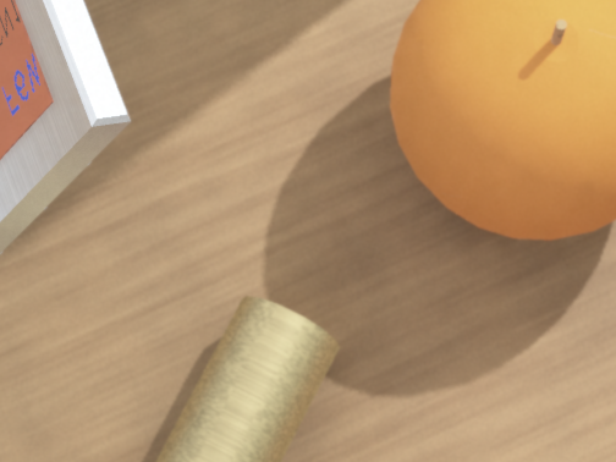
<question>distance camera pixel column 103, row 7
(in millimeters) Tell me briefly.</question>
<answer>Close to 588 millimeters.</answer>
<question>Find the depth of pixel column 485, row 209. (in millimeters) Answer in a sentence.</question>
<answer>That's 531 millimeters.</answer>
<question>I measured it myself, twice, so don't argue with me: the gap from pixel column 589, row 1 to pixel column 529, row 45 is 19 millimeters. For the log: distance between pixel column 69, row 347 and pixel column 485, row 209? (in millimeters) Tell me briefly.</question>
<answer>116 millimeters</answer>
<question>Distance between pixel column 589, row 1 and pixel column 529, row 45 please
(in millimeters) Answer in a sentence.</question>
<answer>It comes to 19 millimeters.</answer>
